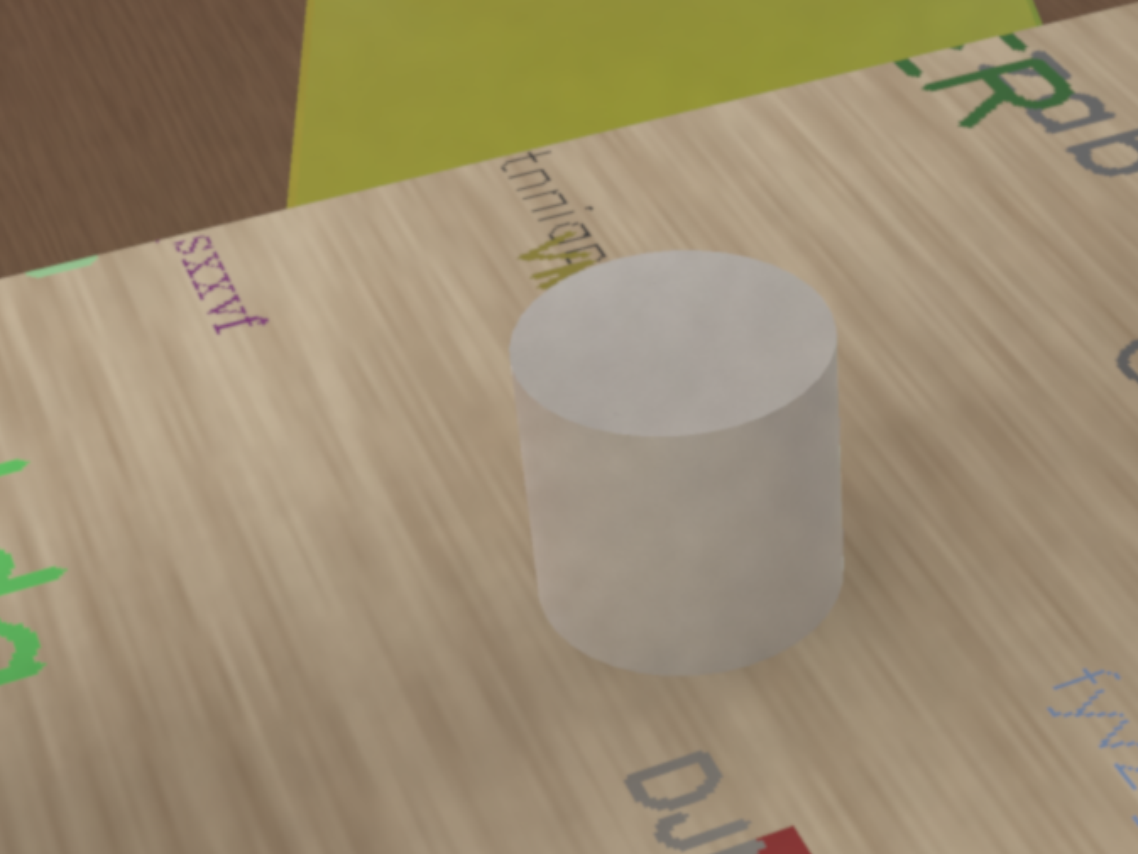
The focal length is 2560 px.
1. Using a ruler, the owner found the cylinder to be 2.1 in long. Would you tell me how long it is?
2.1 in
